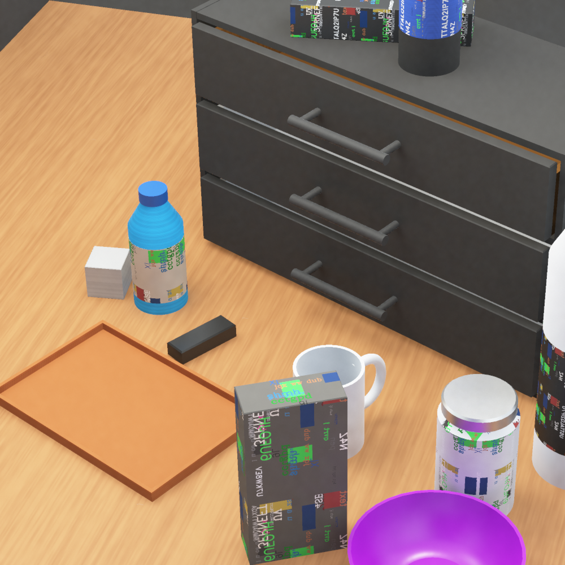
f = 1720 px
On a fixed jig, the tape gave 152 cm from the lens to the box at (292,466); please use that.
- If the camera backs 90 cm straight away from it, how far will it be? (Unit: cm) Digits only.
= 242
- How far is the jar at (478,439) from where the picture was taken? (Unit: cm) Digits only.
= 155
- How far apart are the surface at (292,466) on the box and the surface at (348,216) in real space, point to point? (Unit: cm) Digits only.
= 38
